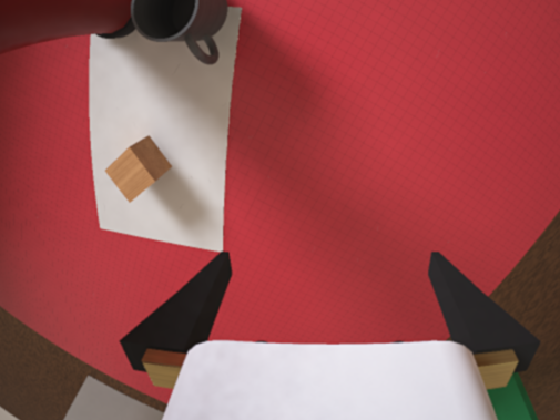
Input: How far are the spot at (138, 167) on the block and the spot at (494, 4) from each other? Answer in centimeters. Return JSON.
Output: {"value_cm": 47.2}
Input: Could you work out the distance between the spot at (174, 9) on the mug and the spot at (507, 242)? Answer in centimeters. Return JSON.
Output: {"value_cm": 55.4}
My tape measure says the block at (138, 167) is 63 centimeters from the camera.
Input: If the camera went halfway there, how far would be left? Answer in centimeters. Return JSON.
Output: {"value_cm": 31.5}
